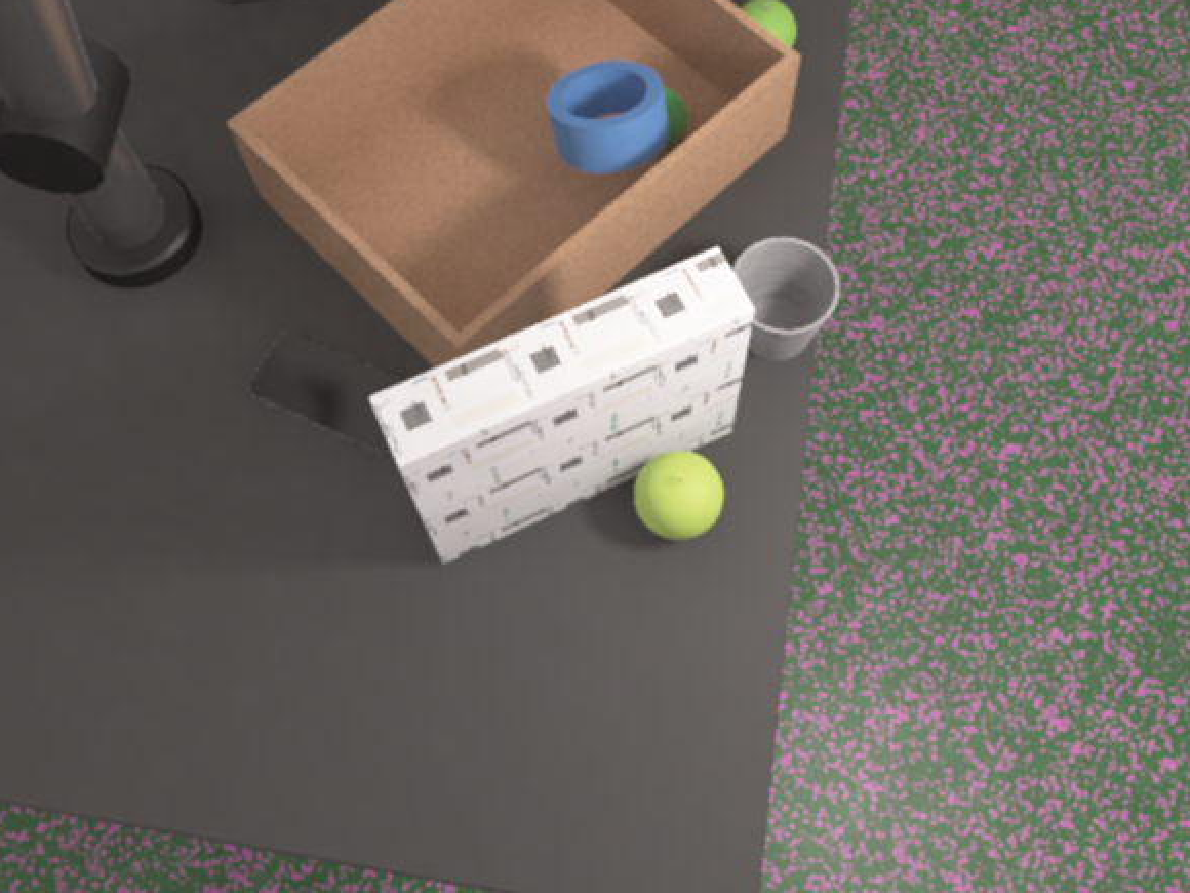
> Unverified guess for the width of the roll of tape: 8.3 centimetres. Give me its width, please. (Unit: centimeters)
9.6
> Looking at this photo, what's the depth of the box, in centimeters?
90.2
